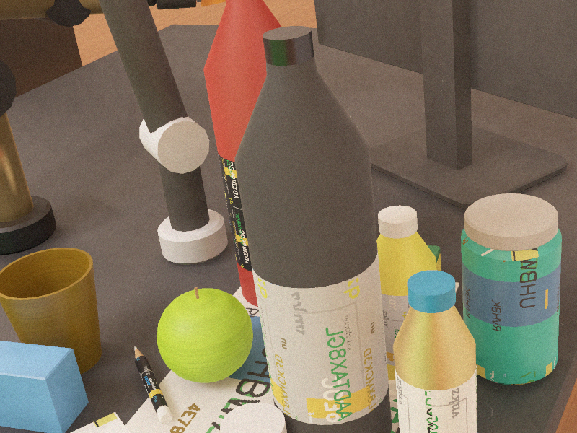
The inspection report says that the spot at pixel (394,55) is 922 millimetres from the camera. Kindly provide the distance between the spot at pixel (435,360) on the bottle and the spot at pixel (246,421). 136 millimetres
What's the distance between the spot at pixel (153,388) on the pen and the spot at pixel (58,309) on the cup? 89 millimetres
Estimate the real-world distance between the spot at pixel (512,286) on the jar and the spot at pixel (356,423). 132 millimetres
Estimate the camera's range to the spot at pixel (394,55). 922 millimetres
